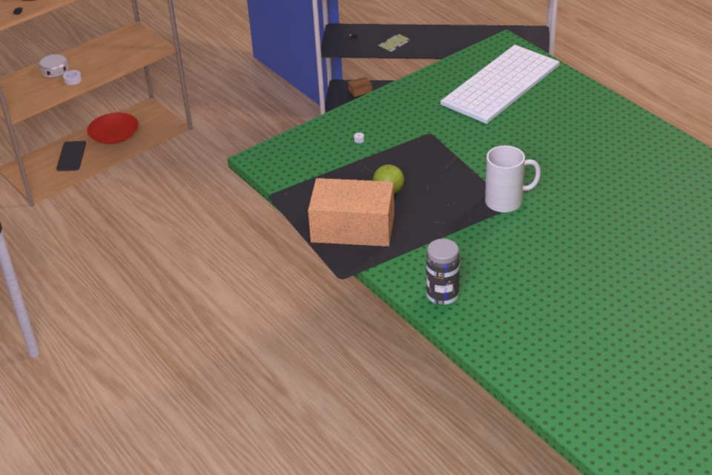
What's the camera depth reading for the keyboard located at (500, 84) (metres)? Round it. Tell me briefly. The keyboard located at (500, 84) sits about 2.8 metres away.
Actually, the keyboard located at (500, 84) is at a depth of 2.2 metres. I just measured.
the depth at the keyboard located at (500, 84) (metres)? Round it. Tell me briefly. Based on your figure, 2.2 metres.
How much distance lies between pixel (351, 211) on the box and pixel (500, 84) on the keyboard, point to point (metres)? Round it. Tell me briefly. 0.5 metres
